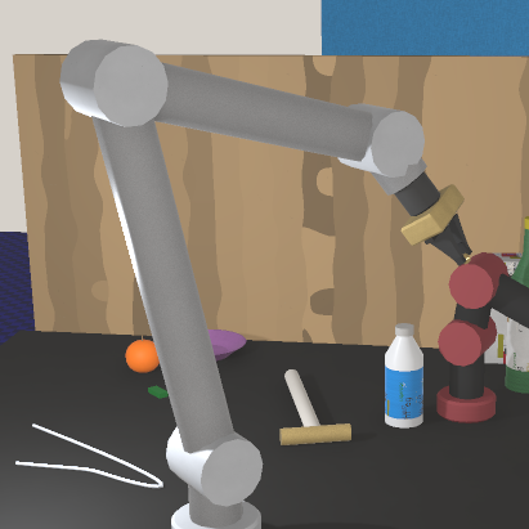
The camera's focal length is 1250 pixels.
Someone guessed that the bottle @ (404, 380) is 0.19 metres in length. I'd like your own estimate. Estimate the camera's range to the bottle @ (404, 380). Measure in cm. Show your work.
True size: about 16.9 cm
Edge pixels: (404, 323), (404, 426)
Apparent size = 426 - 323 = 103 px
Distance = focal length * true size / apparent size = 1250 * 16.9 / 103 = 205.1 cm
